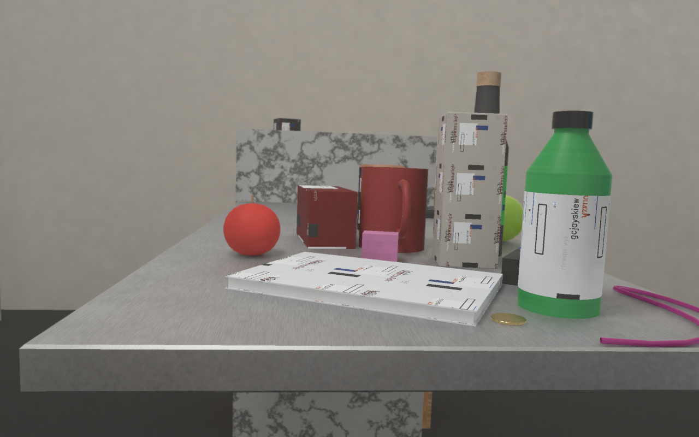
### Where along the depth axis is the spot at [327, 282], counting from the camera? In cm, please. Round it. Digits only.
45

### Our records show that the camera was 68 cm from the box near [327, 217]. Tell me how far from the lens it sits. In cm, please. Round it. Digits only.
68

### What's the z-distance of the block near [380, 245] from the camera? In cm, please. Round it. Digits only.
60

